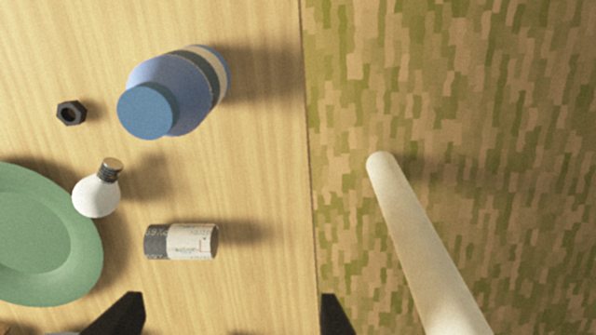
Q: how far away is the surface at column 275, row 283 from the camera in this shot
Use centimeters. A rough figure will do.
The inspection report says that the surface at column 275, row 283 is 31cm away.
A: 31
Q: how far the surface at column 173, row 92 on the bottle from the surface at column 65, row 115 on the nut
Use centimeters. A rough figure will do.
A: 13
